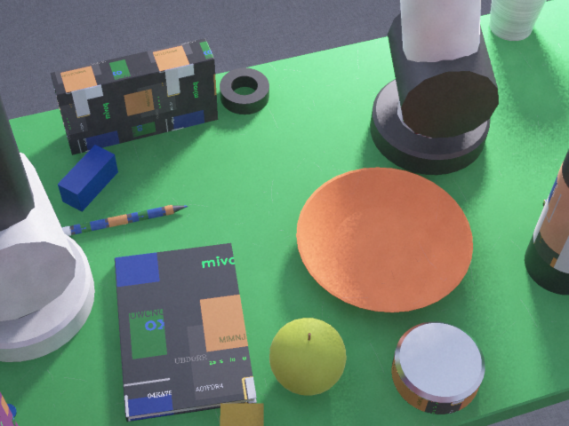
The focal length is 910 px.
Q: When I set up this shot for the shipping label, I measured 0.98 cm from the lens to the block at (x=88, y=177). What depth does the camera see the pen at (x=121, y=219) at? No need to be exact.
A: Roughly 0.98 m.
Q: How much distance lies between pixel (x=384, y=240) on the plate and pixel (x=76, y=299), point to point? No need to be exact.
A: Roughly 0.33 m.
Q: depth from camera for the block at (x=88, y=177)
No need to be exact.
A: It looks closer to 0.98 m, so I'd double-check that 0.98 cm.
